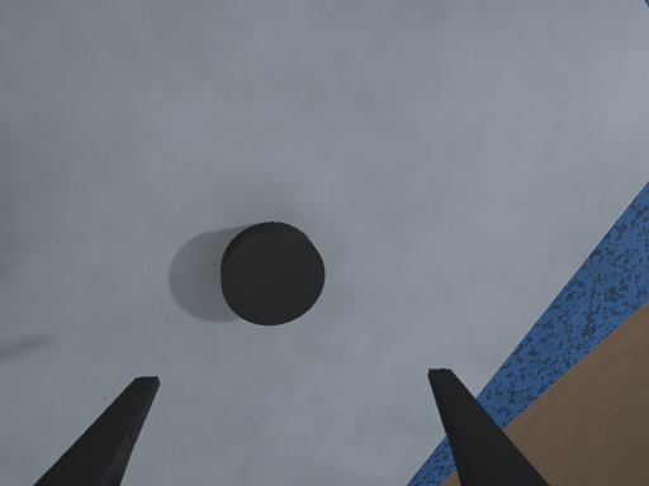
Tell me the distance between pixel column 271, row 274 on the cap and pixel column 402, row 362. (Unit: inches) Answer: 4.9
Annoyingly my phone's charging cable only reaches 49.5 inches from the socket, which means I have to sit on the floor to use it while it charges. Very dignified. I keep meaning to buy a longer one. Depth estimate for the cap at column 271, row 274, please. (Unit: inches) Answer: 7.3
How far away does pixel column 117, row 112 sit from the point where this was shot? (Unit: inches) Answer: 6.2
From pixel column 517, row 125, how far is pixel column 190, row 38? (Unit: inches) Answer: 7.1
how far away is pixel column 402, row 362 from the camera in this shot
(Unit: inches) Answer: 10
